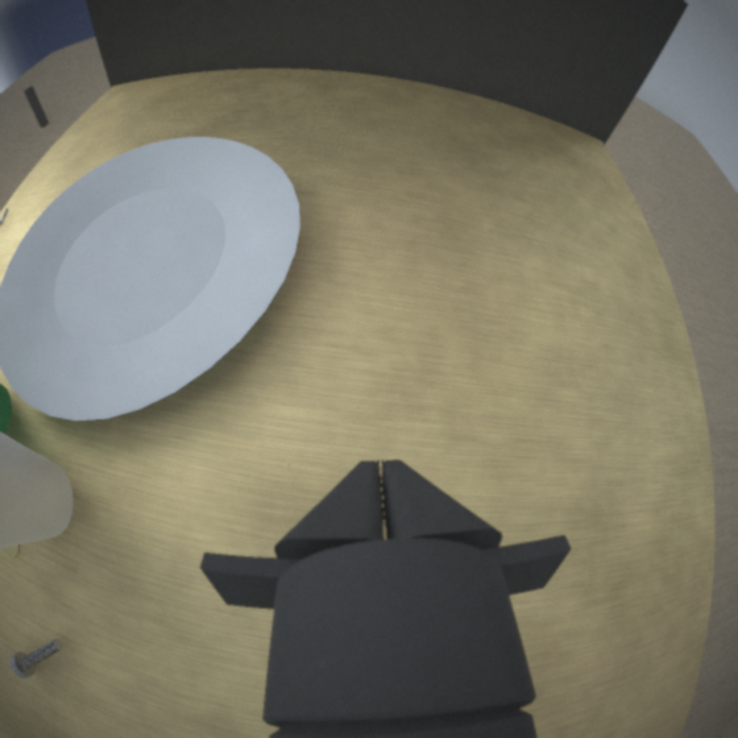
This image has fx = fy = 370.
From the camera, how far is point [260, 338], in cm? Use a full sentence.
Point [260, 338] has a depth from the camera of 22 centimeters.
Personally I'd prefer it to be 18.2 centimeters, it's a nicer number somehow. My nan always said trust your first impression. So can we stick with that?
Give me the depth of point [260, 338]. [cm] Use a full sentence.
In camera coordinates, point [260, 338] has a depth of 22 centimeters.
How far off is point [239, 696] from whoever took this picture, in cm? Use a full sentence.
Seen from the camera, point [239, 696] lies at a depth of 13.7 centimeters.
